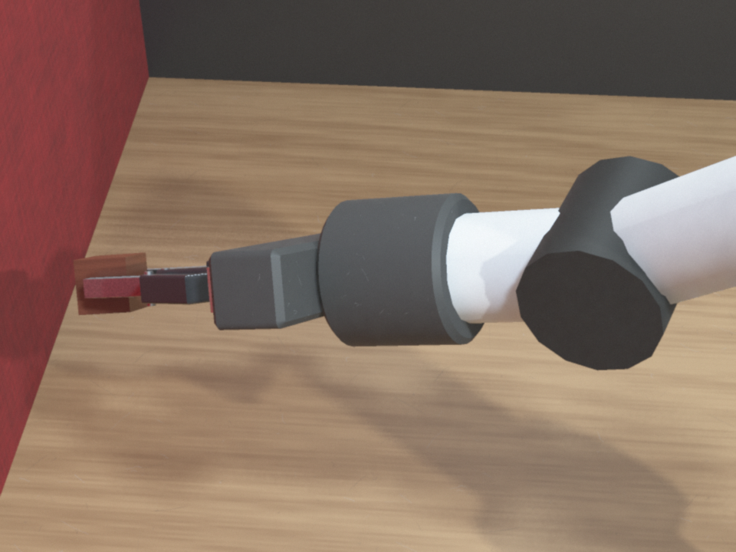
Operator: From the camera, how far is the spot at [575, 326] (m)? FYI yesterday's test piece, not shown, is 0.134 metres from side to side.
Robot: 0.643 metres
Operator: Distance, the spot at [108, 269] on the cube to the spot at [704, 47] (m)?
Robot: 0.571 metres
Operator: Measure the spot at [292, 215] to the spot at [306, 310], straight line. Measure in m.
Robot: 0.396 metres
